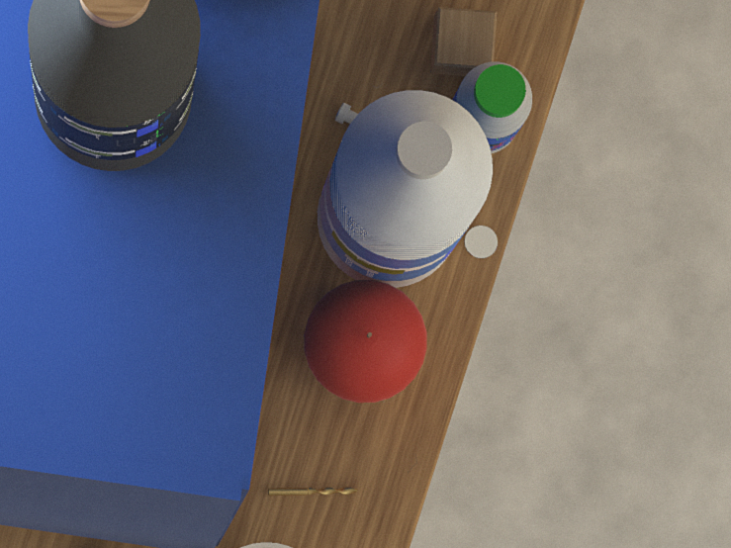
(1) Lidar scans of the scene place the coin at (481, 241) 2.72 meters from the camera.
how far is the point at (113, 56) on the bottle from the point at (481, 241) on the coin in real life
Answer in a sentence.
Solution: The 3D distance between the point at (481, 241) on the coin and the point at (113, 56) on the bottle comes to 0.85 meters.
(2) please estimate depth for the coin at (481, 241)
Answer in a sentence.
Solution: The z-distance from the camera to the coin at (481, 241) is 2.72 meters.
